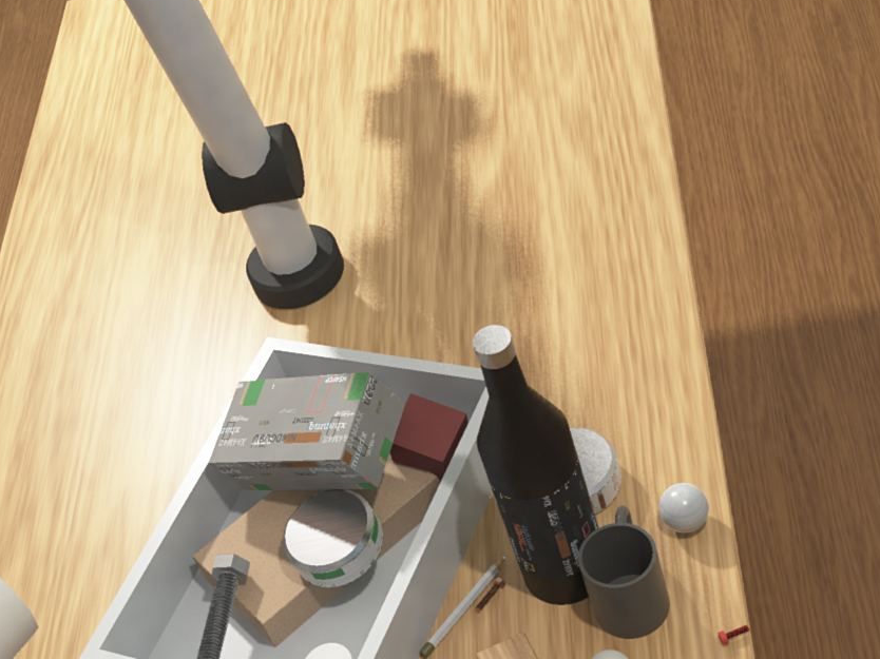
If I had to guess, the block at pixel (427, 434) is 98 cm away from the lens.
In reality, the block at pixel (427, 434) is 6 cm wide.
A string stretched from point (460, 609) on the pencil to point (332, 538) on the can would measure 13 cm.
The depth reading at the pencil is 147 cm.
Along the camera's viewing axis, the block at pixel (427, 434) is 153 cm out.
